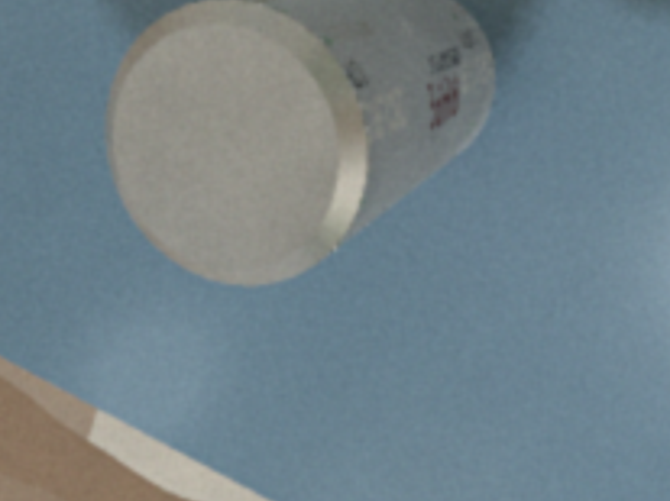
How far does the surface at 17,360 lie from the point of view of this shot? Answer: approx. 38.6 centimeters
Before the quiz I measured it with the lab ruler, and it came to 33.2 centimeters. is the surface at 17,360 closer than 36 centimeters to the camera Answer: yes
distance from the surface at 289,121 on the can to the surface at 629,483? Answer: approx. 16.9 centimeters
